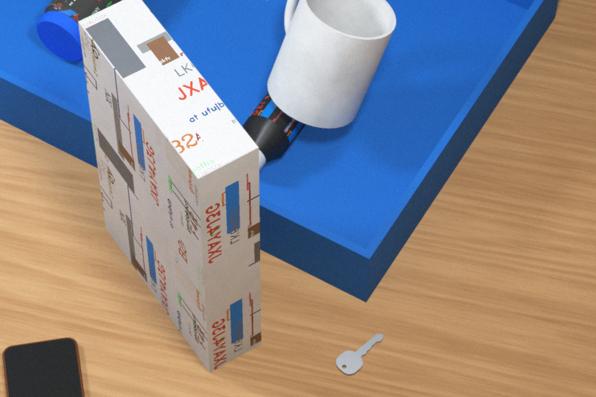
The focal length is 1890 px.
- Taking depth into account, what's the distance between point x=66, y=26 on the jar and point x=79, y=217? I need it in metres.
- 0.19 meters
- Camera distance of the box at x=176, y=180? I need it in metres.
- 1.51 meters
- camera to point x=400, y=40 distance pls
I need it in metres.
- 1.93 meters
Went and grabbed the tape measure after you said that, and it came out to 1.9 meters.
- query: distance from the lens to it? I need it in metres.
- 1.9 meters
